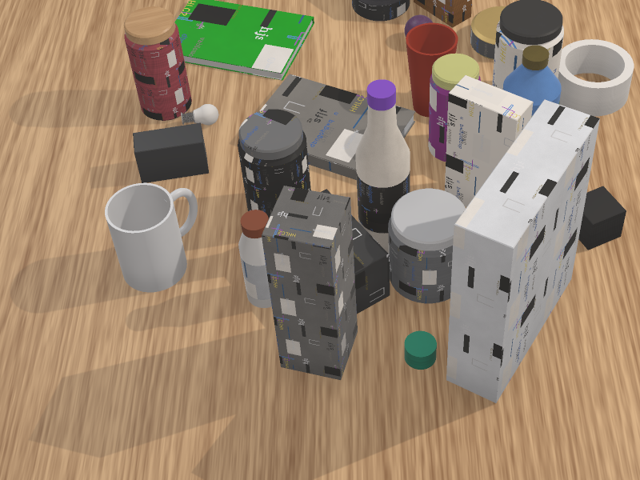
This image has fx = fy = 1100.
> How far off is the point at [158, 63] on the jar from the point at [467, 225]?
57 cm
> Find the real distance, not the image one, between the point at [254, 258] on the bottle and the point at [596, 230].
39.4 cm
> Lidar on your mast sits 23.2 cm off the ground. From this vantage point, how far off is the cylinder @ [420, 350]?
116.8 cm
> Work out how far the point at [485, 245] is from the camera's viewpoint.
97.9 cm
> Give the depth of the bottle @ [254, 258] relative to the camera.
118.3 cm
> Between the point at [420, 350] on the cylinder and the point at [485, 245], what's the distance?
22.3 cm
